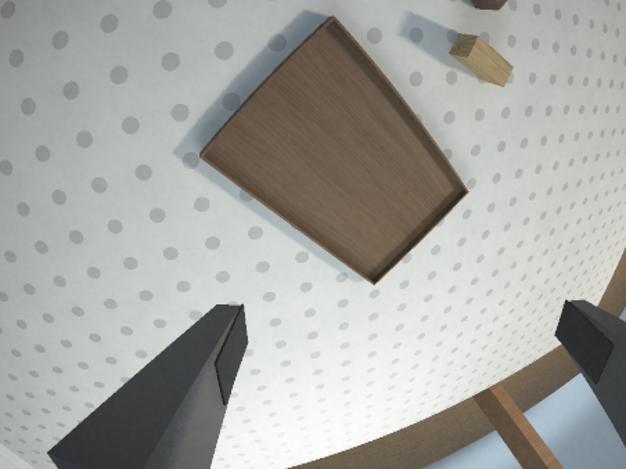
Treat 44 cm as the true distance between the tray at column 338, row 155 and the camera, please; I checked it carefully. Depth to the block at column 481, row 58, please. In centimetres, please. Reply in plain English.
The depth is 38 cm.

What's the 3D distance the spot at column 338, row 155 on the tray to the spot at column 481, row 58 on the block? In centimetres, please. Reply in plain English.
I get 22.8 cm.

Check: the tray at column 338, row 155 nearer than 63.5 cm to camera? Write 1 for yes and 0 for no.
1

